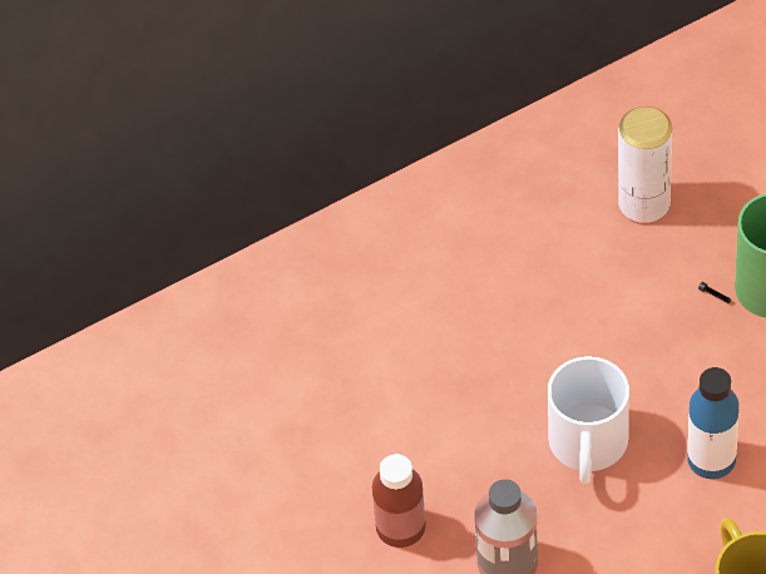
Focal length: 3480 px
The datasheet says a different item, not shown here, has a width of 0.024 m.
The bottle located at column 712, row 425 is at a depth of 3.29 m.
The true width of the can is 0.05 m.
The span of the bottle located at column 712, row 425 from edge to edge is 0.05 m.
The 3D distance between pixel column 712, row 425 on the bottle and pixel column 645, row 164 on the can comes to 0.31 m.
